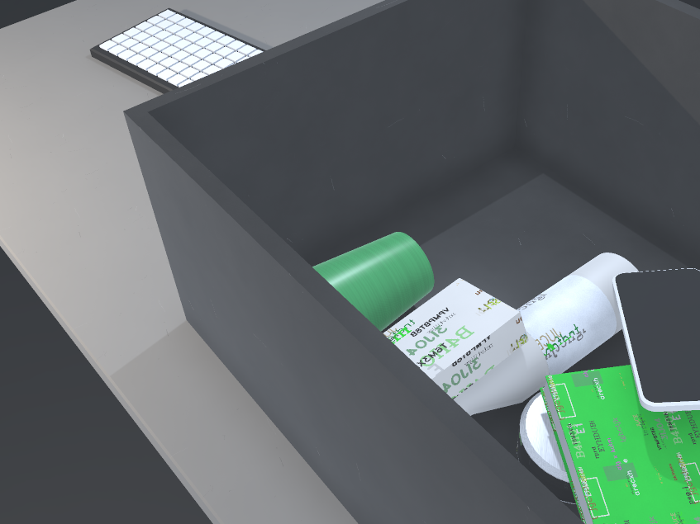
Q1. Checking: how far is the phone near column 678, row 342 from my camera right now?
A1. 0.585 m

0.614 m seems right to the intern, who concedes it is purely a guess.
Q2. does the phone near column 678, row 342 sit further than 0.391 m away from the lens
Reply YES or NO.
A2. YES

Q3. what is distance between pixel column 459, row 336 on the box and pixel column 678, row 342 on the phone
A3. 0.153 m

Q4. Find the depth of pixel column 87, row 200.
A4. 0.87 m

